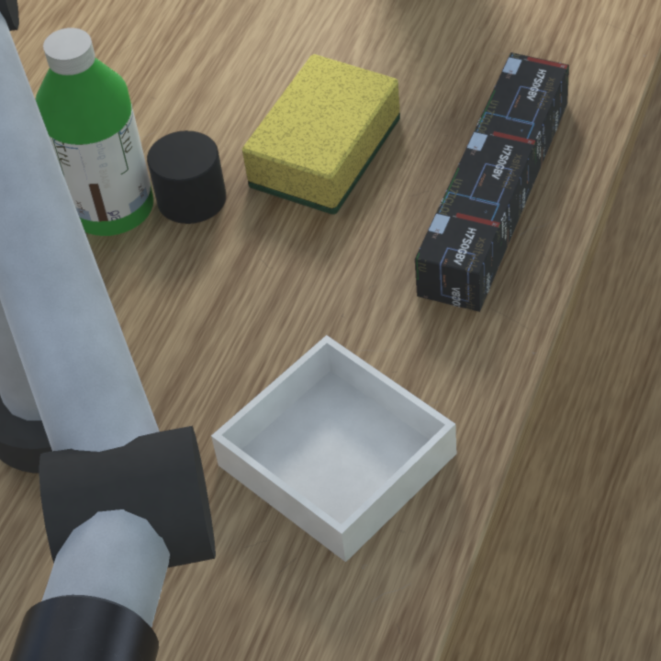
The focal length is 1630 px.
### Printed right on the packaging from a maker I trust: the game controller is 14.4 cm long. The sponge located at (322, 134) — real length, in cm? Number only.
11.5

